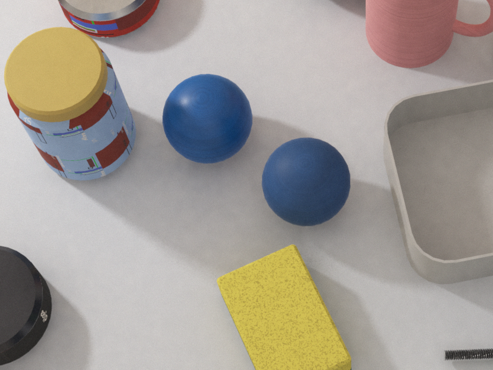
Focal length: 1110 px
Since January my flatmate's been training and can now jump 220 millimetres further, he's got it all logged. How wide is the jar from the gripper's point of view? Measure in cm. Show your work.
Depth ≈ 80.5 cm
Endpoints: (26, 130), (116, 76)
Size in pixels = √((116 − 26)² + (130 − 76)²) = 105 px
True size = depth × size in pixels / focal length = 80.5 × 105 / 1110 = 7.6 cm
